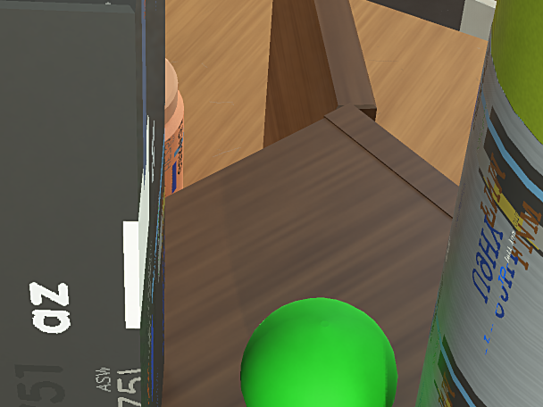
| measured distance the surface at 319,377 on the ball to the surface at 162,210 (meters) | 0.06 |
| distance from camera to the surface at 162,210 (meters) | 0.33 |
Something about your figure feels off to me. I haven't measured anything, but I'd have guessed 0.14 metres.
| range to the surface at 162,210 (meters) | 0.33 |
